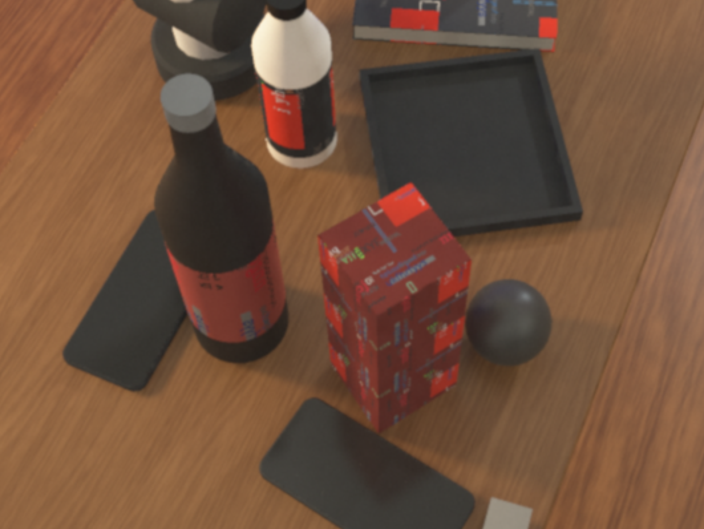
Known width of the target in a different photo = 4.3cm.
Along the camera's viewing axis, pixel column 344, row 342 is 85.5cm out.
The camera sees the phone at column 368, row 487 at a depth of 88.7cm.
